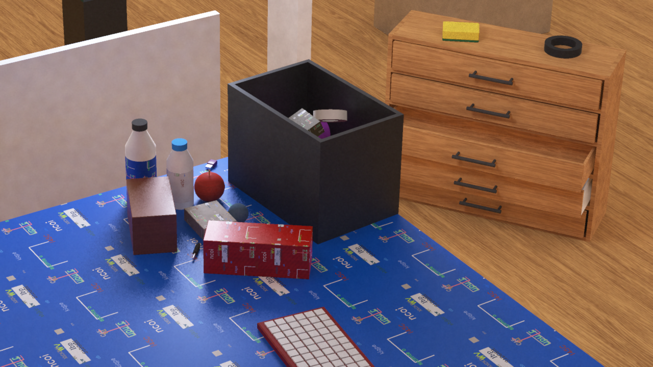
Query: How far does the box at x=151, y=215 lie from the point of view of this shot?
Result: 3.06 m
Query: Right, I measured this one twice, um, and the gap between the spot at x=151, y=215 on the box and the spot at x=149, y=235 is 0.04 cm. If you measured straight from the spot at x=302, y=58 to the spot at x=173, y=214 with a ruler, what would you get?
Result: 1.82 m
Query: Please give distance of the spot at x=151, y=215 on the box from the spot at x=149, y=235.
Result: That 0.04 cm doesn't fit this picture. I'd estimate 0.04 m.
